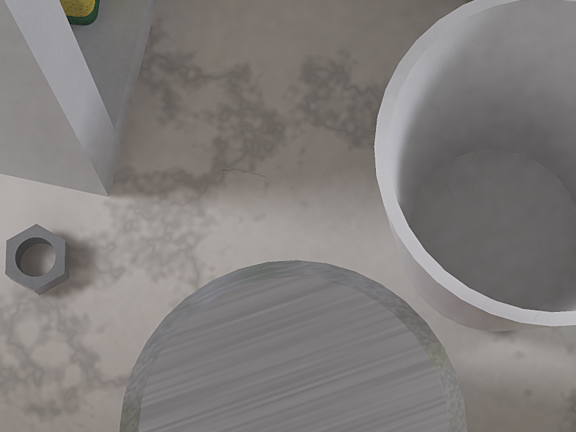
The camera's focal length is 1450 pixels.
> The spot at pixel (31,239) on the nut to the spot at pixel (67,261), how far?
11 mm
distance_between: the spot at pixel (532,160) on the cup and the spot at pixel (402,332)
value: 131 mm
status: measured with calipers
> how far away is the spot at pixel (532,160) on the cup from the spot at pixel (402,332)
131 mm
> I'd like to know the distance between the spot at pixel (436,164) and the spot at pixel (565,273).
43 mm
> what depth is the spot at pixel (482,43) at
312 mm
